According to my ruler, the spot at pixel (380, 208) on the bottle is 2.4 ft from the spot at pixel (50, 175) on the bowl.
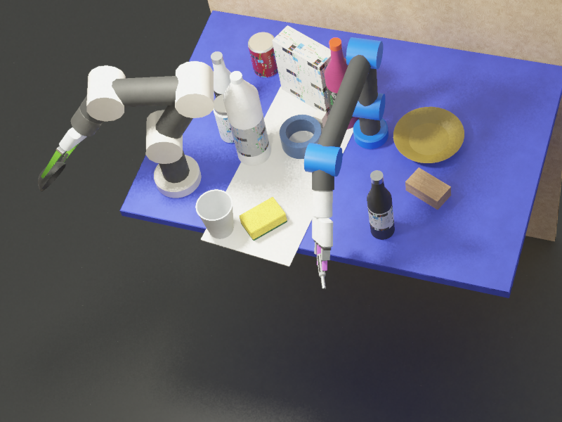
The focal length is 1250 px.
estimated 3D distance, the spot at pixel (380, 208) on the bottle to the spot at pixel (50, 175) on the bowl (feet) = 2.4
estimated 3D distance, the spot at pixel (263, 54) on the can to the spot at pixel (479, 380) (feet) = 3.5
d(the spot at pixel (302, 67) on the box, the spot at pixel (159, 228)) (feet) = 3.4
